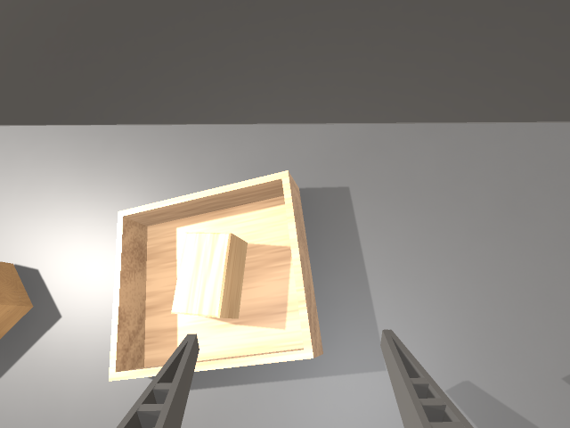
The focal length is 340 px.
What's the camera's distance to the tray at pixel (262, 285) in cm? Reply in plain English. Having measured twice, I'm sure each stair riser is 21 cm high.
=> Around 20.9 cm.
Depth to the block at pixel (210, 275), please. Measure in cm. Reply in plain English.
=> I'd estimate 19.1 cm.
